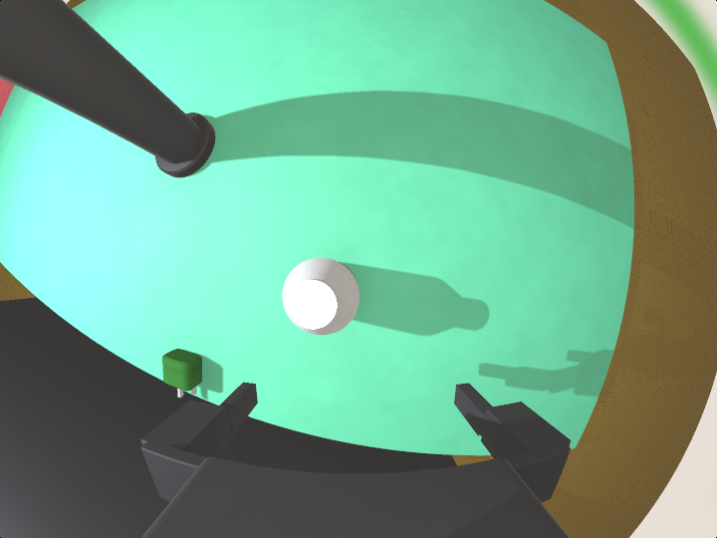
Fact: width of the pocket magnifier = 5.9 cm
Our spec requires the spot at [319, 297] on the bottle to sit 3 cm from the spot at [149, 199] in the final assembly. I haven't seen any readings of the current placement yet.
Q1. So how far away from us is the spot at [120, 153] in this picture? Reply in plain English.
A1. The spot at [120, 153] sits 29.8 cm from the camera.

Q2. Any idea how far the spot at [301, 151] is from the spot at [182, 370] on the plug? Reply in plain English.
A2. Measured in 3D, the distance from the spot at [182, 370] on the plug to the spot at [301, 151] is 29.3 cm.

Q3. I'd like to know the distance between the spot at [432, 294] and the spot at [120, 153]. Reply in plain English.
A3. The 3D distance between the spot at [432, 294] and the spot at [120, 153] comes to 50.4 cm.

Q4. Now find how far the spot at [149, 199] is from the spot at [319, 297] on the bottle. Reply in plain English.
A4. In the real scene, the spot at [319, 297] on the bottle and the spot at [149, 199] are separated by 31.8 cm, point to point.

